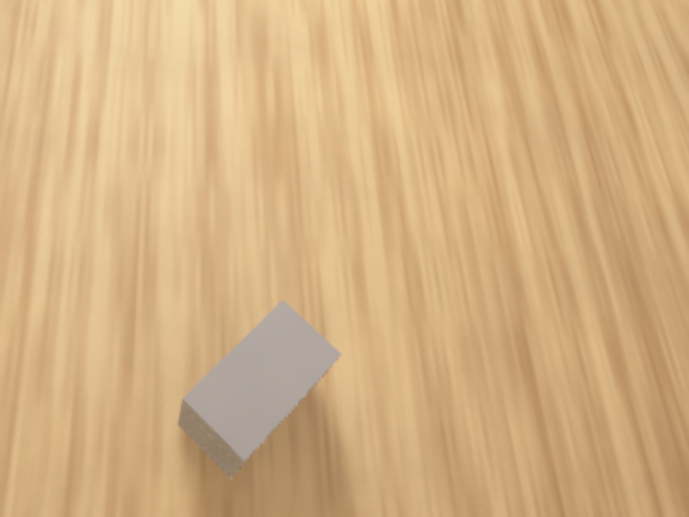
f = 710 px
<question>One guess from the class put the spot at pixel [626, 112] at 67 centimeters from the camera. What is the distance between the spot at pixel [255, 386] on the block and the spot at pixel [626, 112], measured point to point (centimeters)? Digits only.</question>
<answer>25.2</answer>
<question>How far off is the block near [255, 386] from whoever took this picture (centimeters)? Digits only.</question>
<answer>22.6</answer>
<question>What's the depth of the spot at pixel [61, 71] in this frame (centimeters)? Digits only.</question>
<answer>30.2</answer>
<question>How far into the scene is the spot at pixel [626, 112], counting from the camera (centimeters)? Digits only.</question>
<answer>37.3</answer>
